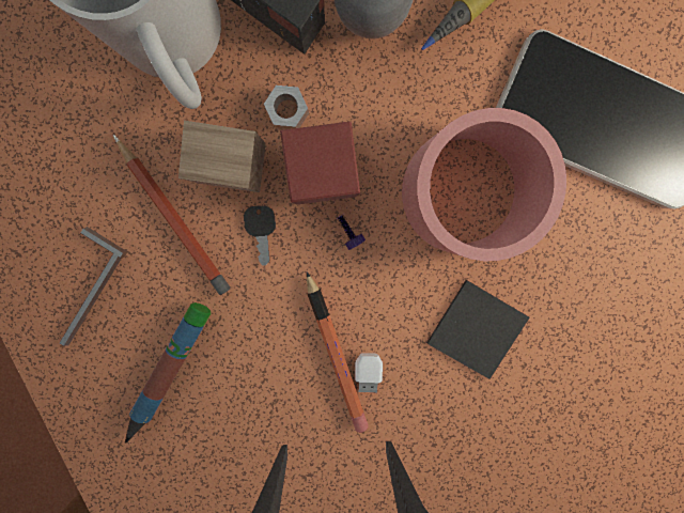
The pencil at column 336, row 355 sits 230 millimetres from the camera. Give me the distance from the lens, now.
230 millimetres.
